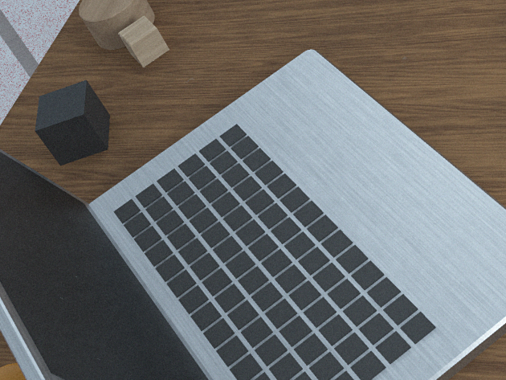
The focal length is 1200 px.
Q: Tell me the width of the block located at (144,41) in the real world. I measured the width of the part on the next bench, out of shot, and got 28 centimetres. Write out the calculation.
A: Distance: about 100.9 cm
Edge pixels: (129, 51), (158, 31)
Apparent span = sqrt((158 - 129)^2 + (51 - 31)^2) = 35 px
Real span = distance * apparent span / focal length = 100.9 * 35 / 1200 = 2.9 cm
